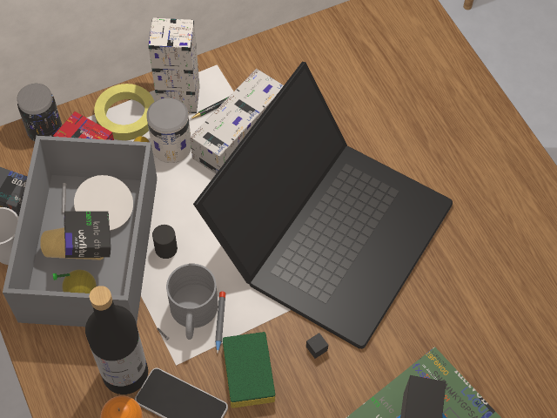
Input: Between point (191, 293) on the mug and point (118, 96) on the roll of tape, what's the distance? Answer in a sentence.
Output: Measured point to point, point (191, 293) on the mug and point (118, 96) on the roll of tape are 0.44 m apart.
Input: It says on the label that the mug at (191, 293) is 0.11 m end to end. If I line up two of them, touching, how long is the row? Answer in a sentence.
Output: That would be 0.22 m.
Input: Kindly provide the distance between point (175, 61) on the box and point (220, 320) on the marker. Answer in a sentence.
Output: Measured in 3D, the distance from point (175, 61) on the box to point (220, 320) on the marker is 0.47 m.
